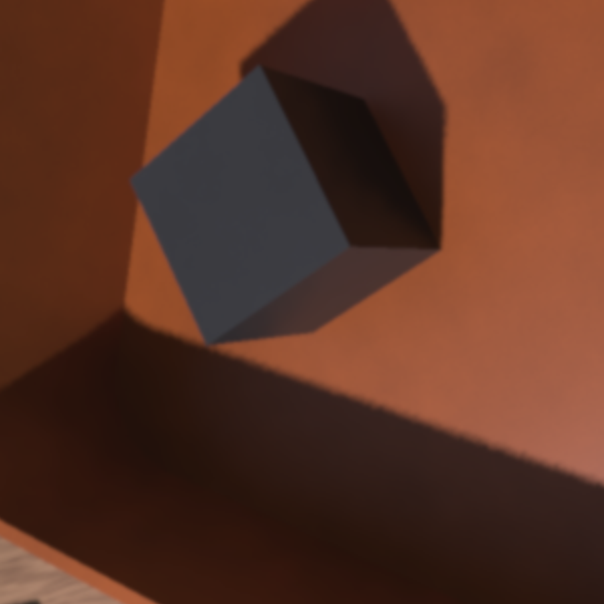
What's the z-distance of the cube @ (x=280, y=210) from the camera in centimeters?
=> 22.1 cm
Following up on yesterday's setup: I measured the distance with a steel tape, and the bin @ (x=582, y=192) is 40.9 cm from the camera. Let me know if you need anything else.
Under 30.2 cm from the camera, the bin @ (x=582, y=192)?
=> nope
